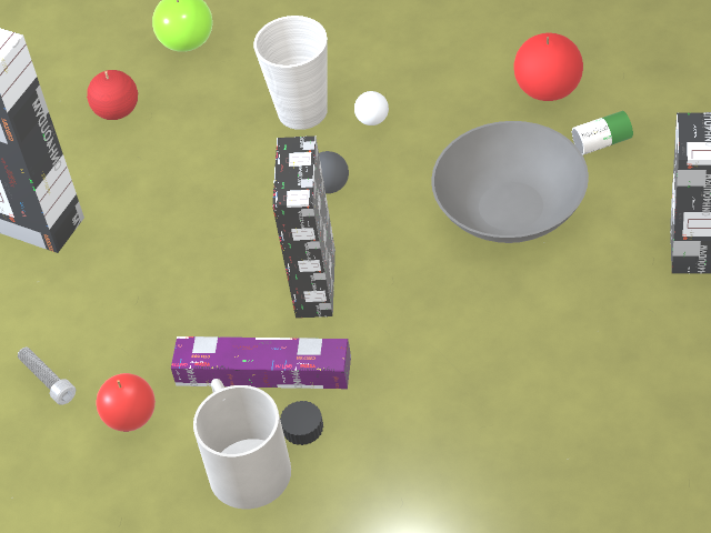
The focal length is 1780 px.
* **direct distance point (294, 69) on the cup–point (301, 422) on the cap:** 0.42 meters
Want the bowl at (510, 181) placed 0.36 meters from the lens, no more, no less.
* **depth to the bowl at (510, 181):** 2 meters
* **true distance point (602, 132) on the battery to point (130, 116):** 0.56 meters
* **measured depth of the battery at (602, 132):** 2 meters
